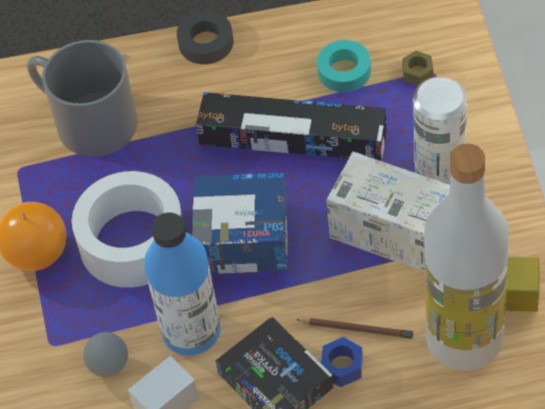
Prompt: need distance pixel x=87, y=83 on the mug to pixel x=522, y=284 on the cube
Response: 0.53 meters

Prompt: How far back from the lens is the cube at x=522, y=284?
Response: 1.73 meters

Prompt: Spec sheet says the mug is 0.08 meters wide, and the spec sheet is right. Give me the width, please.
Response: 0.08 meters

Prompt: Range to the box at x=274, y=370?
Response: 1.61 meters

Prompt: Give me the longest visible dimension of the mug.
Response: 0.12 meters

